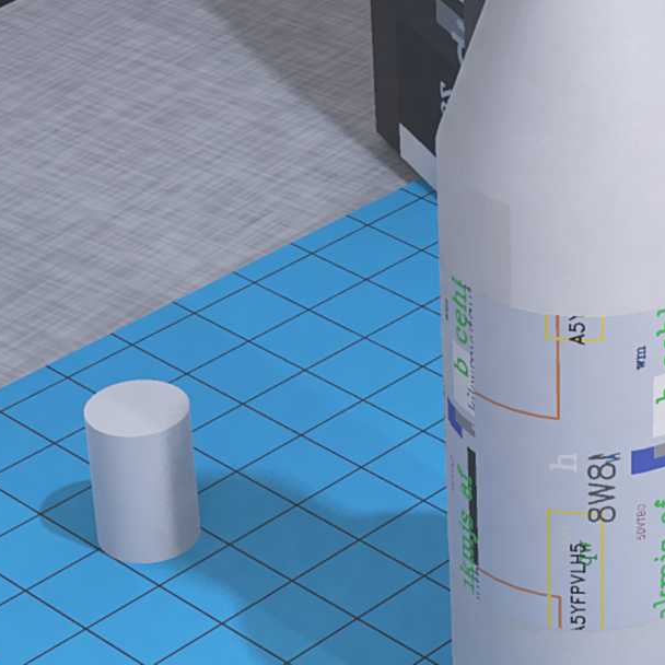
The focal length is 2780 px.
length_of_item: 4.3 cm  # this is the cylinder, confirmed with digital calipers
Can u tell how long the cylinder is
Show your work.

True size ≈ 4.3 cm (given)
Answer: 4.3 cm
